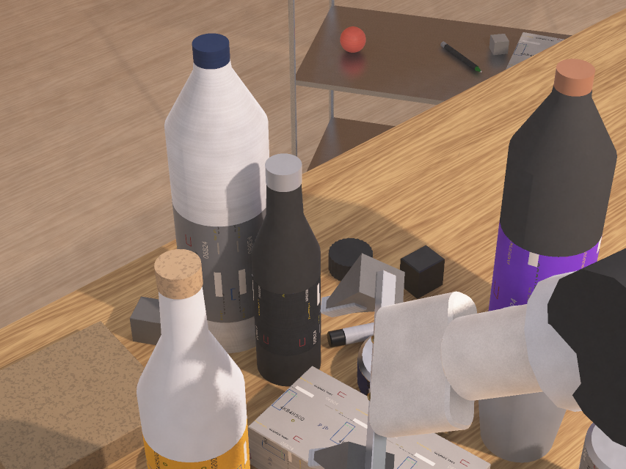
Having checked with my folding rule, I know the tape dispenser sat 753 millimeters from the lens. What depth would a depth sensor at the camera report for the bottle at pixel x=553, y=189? 939 millimeters
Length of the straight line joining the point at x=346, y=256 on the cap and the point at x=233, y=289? 165 millimeters
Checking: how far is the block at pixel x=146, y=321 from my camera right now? 1104 millimeters
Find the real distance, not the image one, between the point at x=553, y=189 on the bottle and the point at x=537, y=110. 66 millimeters
